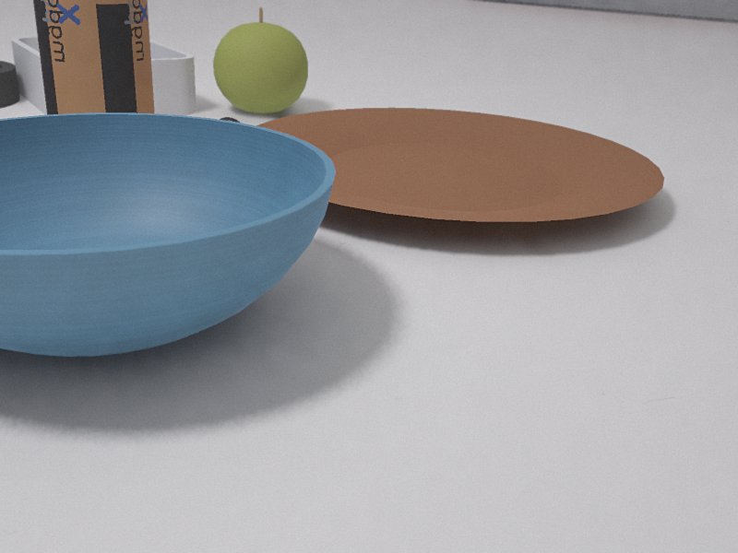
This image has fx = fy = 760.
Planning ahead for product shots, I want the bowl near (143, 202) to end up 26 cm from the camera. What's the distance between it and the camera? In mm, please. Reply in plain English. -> The distance from the camera to the bowl near (143, 202) is 311 mm.
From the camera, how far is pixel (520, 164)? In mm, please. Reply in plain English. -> The distance from the camera to pixel (520, 164) is 451 mm.
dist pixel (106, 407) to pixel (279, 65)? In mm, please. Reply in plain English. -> Going straight from pixel (106, 407) to pixel (279, 65) covers 367 mm.
